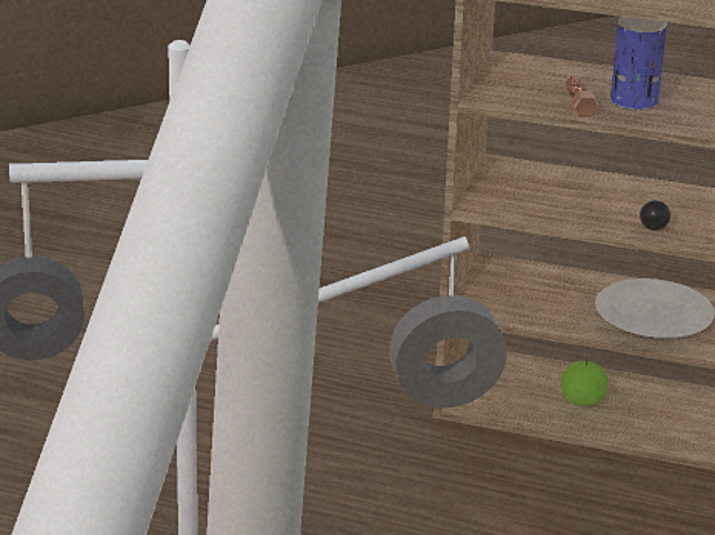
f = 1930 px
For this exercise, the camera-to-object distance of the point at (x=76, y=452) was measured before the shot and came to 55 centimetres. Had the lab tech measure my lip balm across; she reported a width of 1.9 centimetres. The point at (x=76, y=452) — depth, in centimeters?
55 centimeters
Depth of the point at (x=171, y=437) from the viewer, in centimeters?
About 56.7 centimeters
